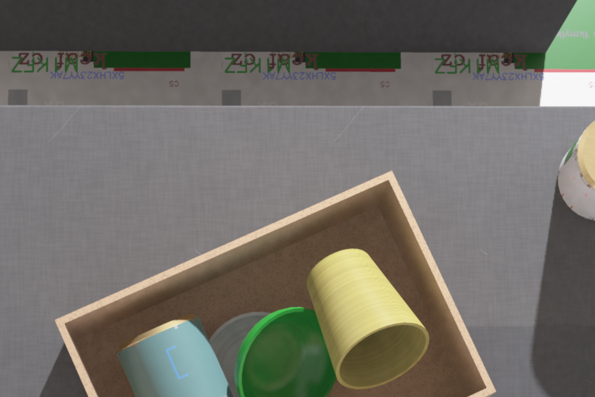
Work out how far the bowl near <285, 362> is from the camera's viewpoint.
1.71 m
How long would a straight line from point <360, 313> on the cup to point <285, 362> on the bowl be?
0.12 m
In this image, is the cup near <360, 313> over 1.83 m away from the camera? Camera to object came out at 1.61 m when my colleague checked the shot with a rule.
No
